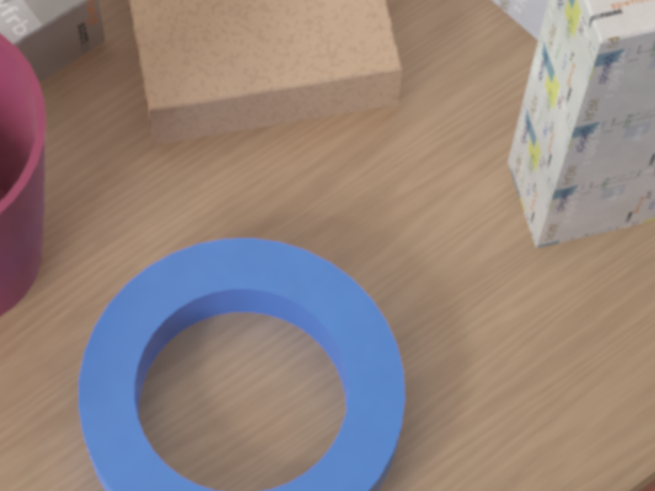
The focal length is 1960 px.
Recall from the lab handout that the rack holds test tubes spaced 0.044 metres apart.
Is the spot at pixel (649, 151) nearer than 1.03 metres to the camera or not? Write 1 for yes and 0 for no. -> 1
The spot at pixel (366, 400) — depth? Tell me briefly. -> The depth is 0.695 metres.
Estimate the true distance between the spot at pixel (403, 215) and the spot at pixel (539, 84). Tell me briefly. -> 0.093 metres or so.
